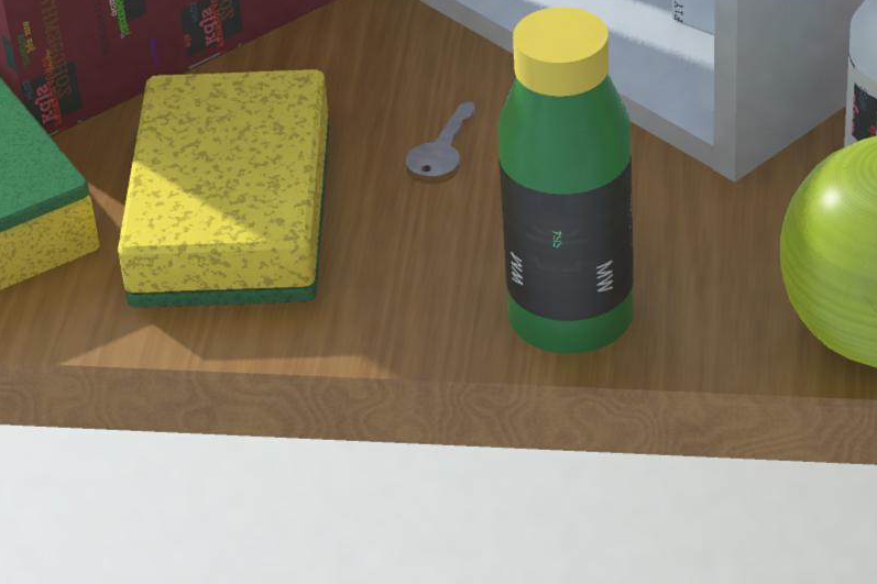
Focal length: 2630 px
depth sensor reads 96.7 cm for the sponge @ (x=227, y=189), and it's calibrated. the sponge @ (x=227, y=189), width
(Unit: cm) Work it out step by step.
Depth = 96.7 cm (as stated)
Opposite edges: (128, 192), (324, 185)
Size in the image = √((324 − 128)² + (192 − 185)²) = 196 px
Actual size = depth × size in the image / focal length = 96.7 × 196 / 2630 = 7.2 cm
